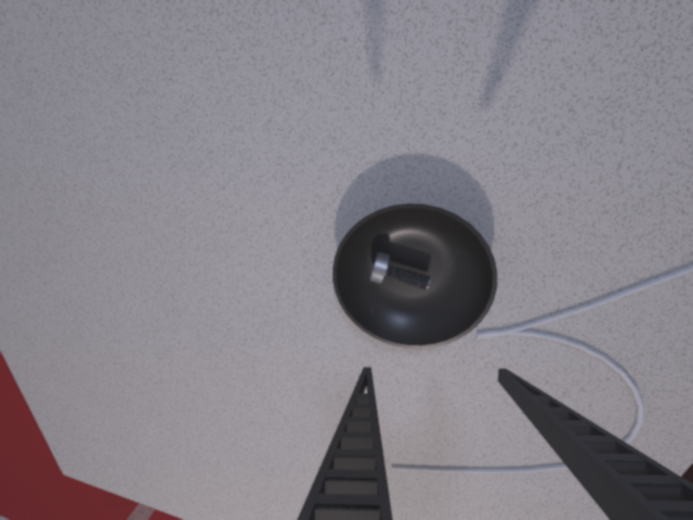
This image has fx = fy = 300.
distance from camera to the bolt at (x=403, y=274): 22 centimeters
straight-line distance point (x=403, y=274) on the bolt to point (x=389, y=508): 16 centimeters
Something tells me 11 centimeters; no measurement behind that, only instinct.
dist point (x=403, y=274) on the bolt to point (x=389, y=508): 16 centimeters
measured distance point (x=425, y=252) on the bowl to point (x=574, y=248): 10 centimeters
